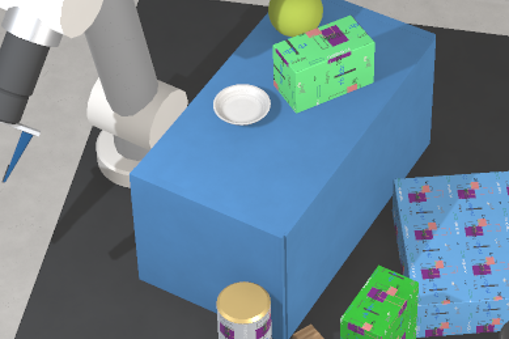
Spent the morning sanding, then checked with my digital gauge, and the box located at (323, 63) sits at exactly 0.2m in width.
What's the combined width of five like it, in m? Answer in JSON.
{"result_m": 1}
